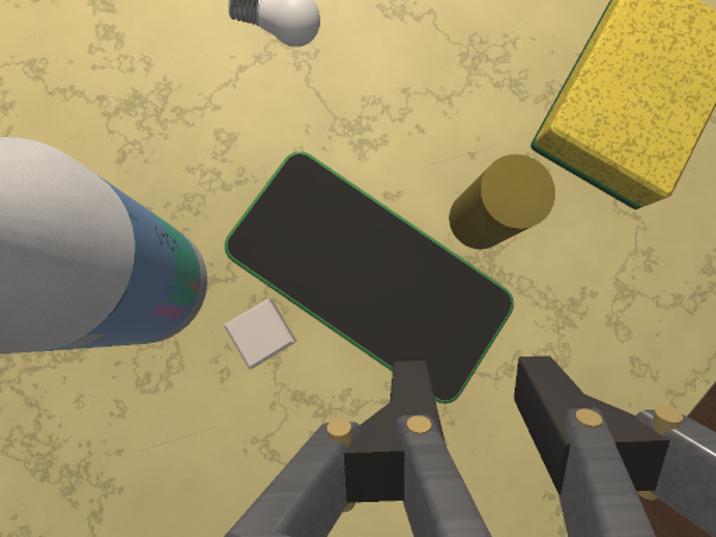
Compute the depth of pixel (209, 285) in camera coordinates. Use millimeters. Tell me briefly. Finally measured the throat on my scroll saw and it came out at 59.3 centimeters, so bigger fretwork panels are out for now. Close to 268 mm.
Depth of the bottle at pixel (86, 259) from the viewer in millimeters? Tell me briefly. It's about 141 mm away.
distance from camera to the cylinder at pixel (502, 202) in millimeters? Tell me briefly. I'd estimate 224 mm.
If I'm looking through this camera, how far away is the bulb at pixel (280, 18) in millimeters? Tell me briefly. 264 mm.
